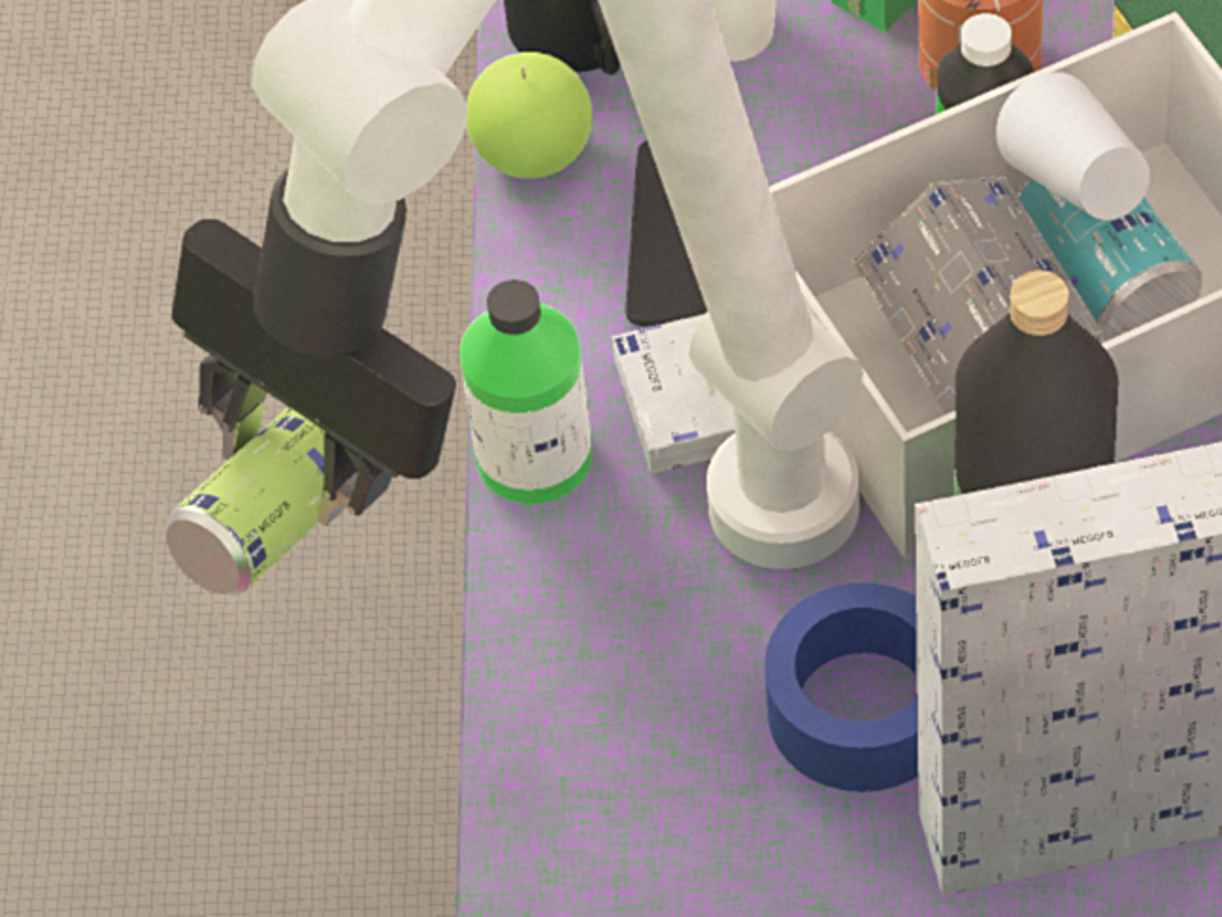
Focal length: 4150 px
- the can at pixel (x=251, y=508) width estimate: 0.05 m.
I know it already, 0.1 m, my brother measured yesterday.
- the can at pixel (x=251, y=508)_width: 0.1 m.
